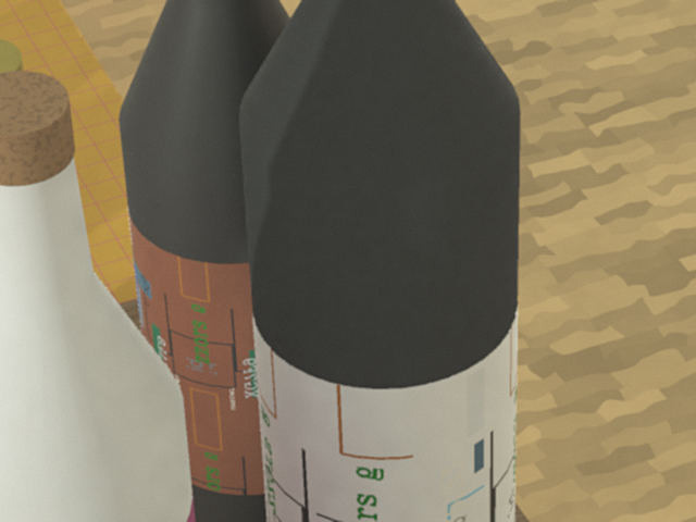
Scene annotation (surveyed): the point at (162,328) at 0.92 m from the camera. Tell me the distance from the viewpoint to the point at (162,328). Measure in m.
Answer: 0.92 m
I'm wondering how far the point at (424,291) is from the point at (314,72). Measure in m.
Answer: 0.079 m
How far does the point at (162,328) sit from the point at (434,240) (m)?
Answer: 0.16 m
